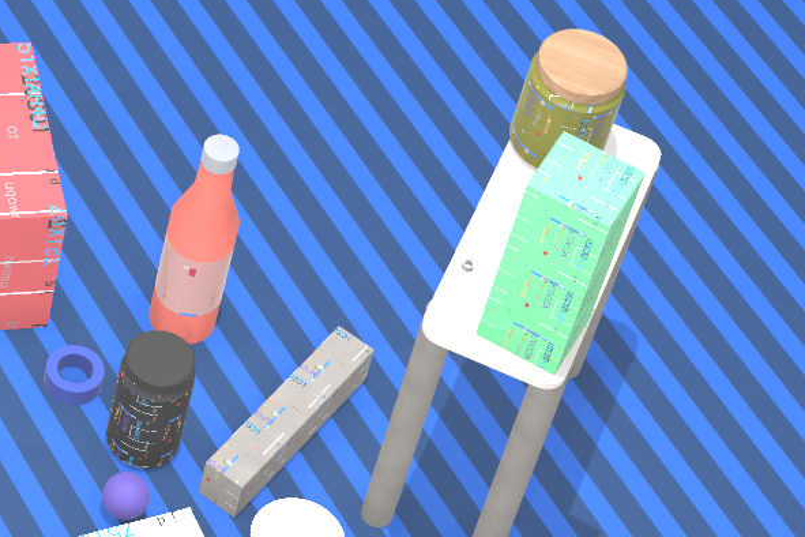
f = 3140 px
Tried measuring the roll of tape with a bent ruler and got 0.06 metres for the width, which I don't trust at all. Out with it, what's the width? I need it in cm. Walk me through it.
Distance ≈ 271.8 cm
Opposite edges: (45, 369), (102, 381)
Span in pixels = sqrt((102 - 45)^2 + (381 - 369)^2) = 58 px
True span = distance * span in pixels / focal length = 271.8 * 58 / 3140 = 5.0 cm
